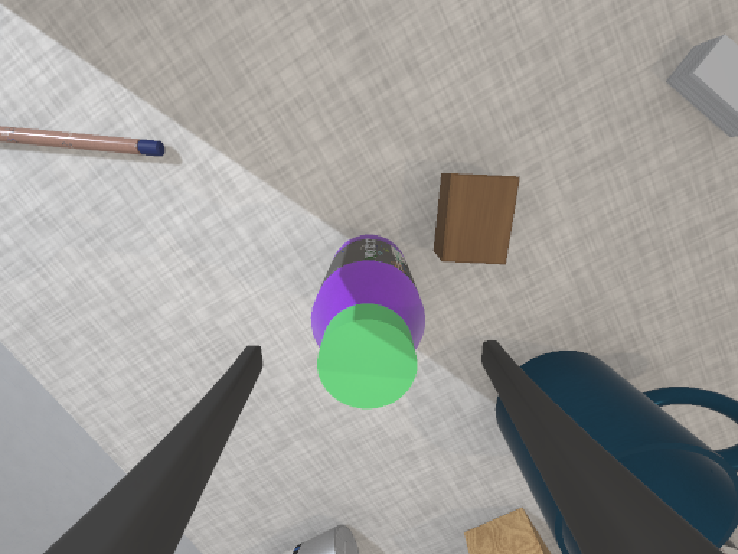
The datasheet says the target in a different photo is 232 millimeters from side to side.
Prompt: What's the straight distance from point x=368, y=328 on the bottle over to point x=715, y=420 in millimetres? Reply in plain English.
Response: Approximately 276 millimetres.

